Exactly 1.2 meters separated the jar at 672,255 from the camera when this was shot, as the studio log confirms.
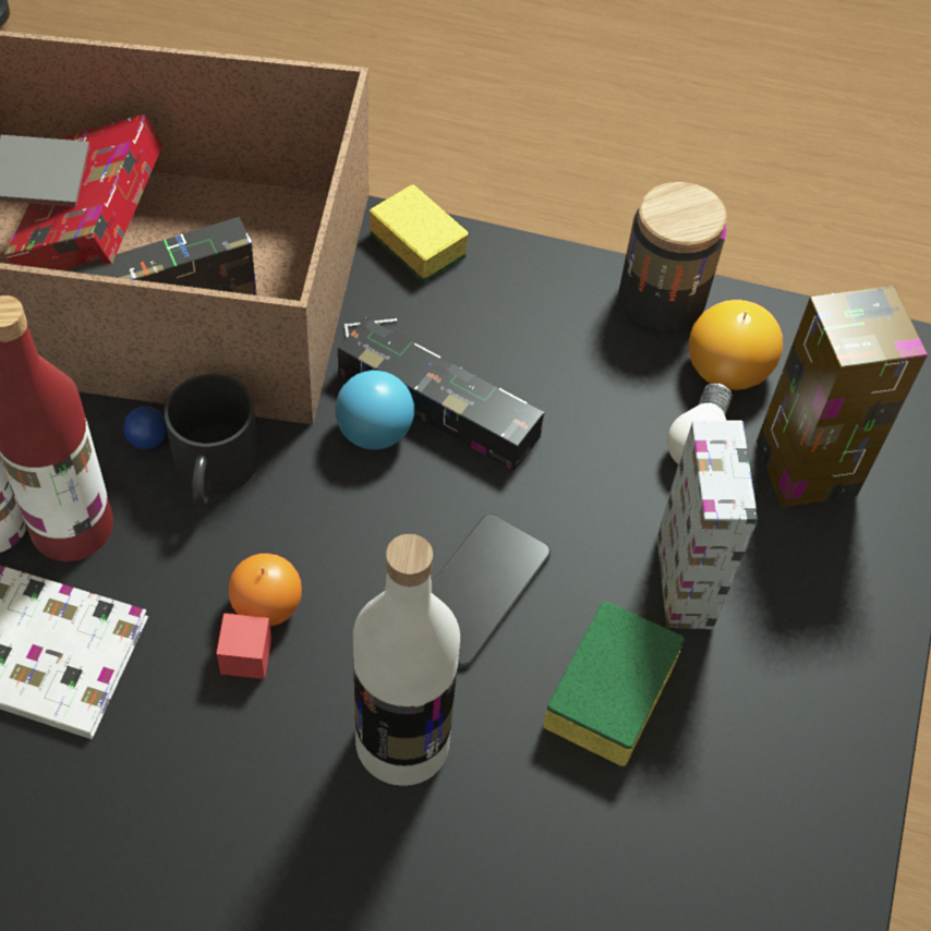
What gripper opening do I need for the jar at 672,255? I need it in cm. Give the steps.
Distance = 120.0 cm (as stated)
Edge pixels: (628, 243), (715, 268)
Span in pixels = √((715 − 628)² + (268 − 243)²) = 91 px
Focal length ≈ 1480 px
Actual span = distance × span in pixels / focal length = 120.0 × 91 / 1480 = 7.4 cm
